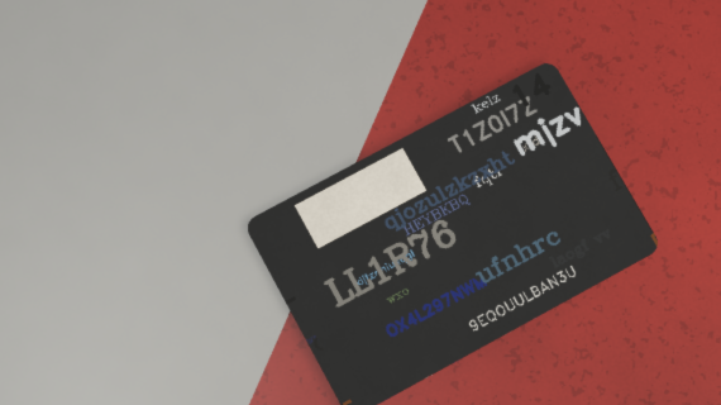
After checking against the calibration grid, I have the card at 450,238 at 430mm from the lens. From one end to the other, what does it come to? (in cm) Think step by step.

Depth = 43.0 cm (given)
Edge pixels: (296, 321), (606, 154)
Size in pixels = √((606 - 296)² + (321 - 154)²) = 352 px
Focal length ≈ 1780 px
True size = depth · size in pixels / focal length = 43.0 · 352 / 1780 = 8.5 cm
